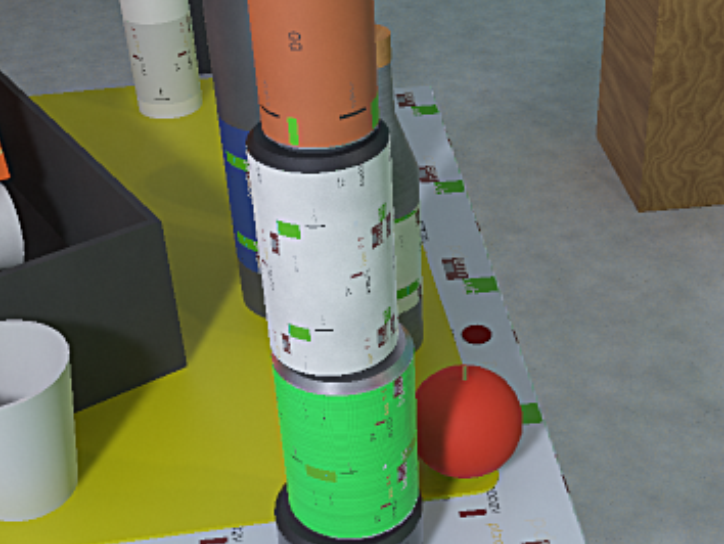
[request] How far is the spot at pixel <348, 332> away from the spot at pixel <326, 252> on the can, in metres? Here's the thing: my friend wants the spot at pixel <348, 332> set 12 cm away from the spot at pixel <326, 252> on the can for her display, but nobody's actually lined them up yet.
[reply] Approximately 0.047 m.
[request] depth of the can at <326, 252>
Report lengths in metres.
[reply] Roughly 0.54 m.
